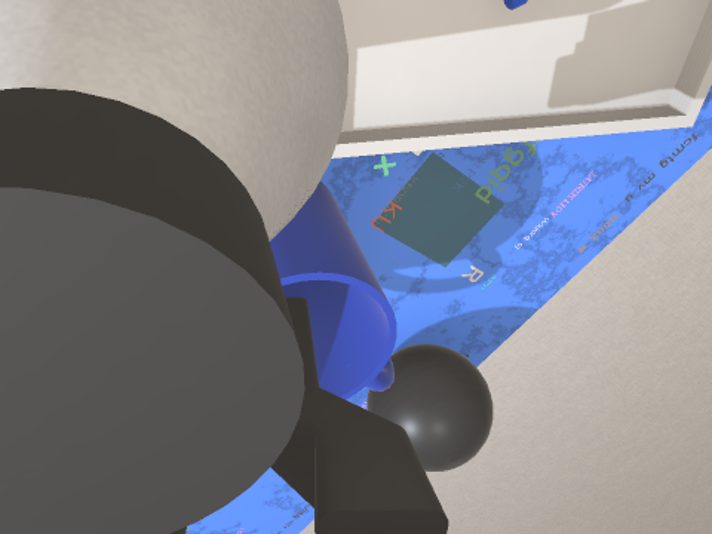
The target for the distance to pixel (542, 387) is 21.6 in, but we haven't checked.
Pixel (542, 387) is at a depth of 70.6 in.
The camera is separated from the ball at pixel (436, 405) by 10.7 in.
